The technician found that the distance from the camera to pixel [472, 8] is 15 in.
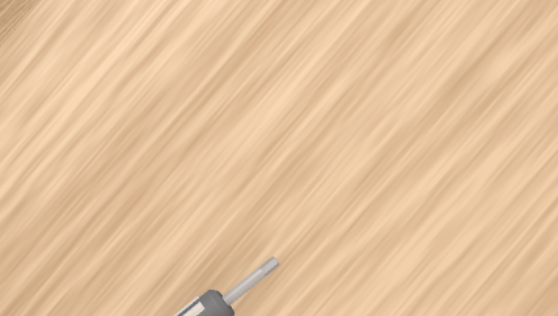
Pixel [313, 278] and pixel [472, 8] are 7.1 in apart.
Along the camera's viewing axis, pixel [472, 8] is 15 in out.
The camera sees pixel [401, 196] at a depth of 14.3 in.
